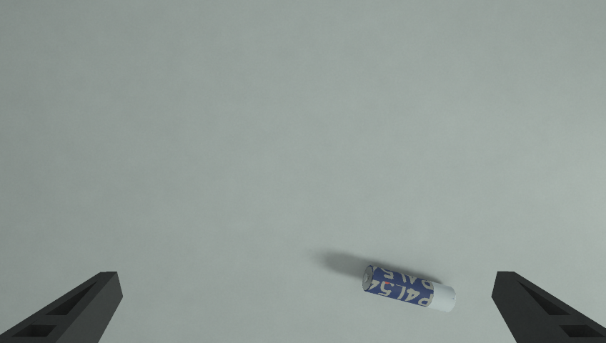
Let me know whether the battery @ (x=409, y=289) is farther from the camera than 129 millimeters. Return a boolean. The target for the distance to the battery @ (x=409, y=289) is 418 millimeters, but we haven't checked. True
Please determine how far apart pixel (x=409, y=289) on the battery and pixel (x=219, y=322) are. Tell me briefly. Roughly 113 millimeters.
